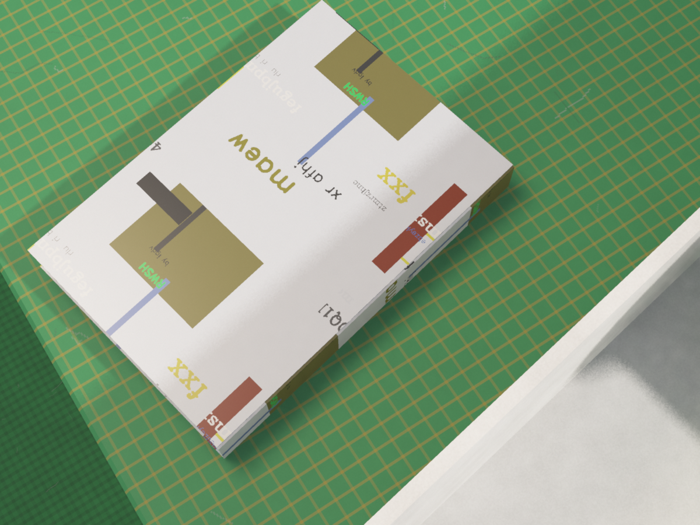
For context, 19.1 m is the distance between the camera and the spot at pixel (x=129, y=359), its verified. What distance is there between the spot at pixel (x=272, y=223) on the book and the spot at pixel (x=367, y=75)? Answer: roughly 3.3in
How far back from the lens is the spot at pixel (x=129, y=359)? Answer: I think there's been a mix-up: it looks like 19.1in, not 19.1 m.
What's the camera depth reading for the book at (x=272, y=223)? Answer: roughly 19.1in
